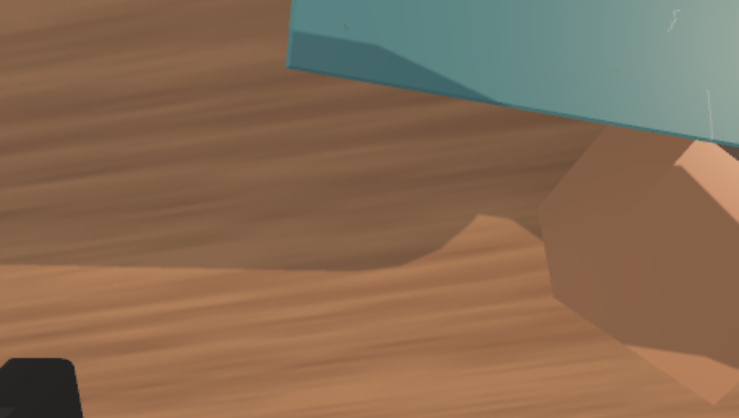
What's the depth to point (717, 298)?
Point (717, 298) sits about 4.2 inches away.
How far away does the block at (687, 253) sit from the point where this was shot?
I'd say 4.1 inches.
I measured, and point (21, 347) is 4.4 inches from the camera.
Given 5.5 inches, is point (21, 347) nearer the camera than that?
Yes
